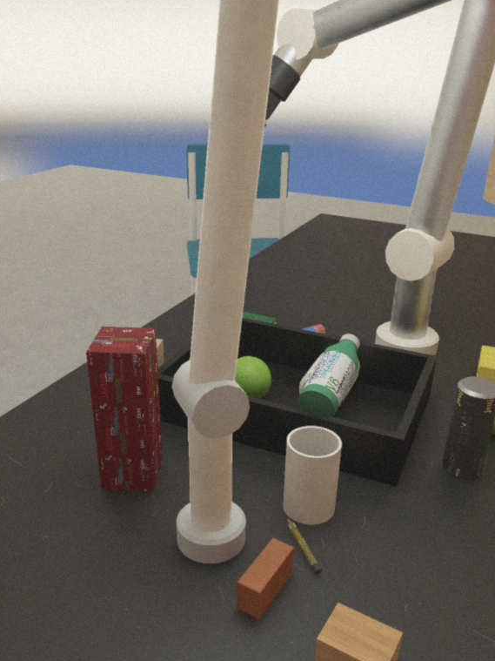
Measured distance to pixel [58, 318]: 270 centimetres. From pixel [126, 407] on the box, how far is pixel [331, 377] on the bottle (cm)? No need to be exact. 26 centimetres.
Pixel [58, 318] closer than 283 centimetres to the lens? Yes.
